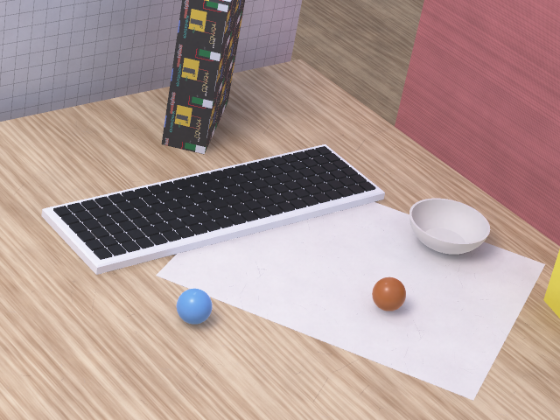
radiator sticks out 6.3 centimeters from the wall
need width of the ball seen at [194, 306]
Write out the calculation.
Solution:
Distance: about 167.2 cm
Endpoints: (177, 306), (212, 306)
Span in the image = 212 - 177 = 35 px
Focal length: about 1520 px
True span = distance * span in the image / focal length = 167.2 * 35 / 1520 = 3.9 cm
